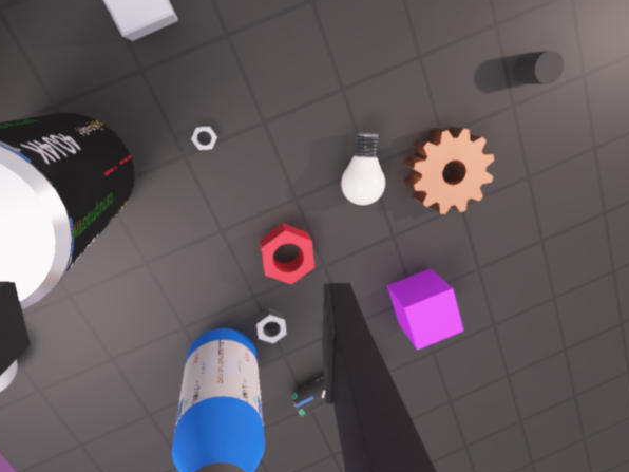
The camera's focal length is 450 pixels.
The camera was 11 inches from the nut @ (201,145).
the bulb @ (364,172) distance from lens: 11 inches
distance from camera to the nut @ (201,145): 11 inches
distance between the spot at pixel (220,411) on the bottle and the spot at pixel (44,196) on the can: 6 inches
